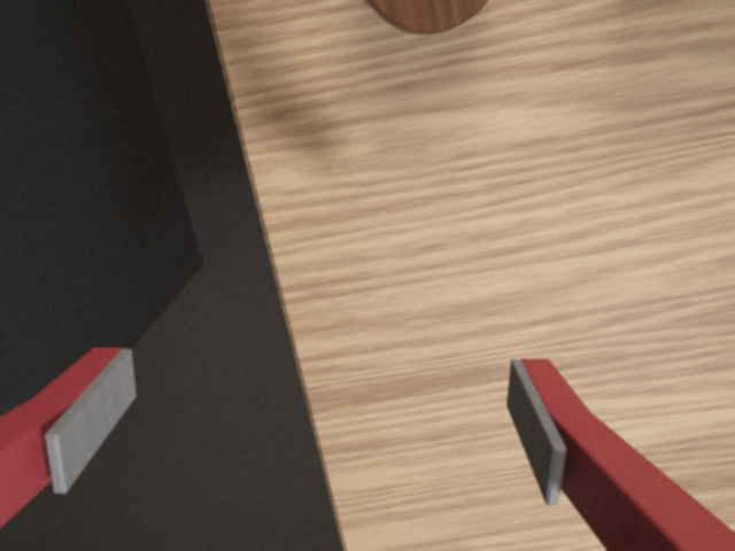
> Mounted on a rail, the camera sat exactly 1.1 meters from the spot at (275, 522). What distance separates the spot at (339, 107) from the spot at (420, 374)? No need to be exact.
Approx. 0.1 meters.
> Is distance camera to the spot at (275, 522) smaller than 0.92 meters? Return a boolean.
False
